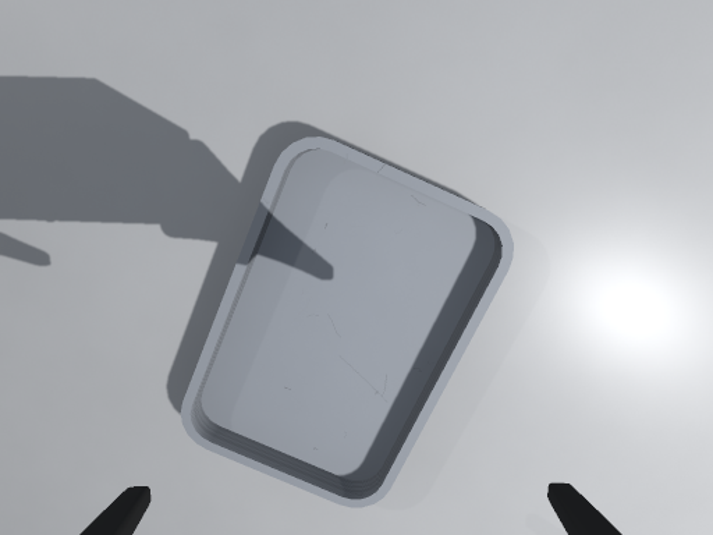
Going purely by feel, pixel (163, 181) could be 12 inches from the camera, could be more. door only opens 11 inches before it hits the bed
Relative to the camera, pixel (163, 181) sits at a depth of 7.5 inches.
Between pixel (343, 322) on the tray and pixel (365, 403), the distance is 1.5 inches.
